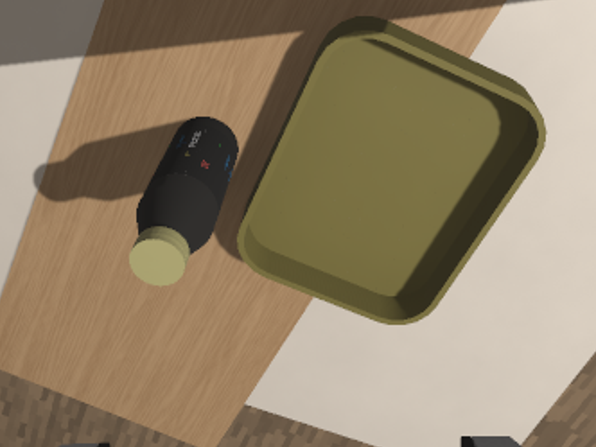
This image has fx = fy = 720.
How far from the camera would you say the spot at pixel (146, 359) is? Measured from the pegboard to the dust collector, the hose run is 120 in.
about 24.3 in

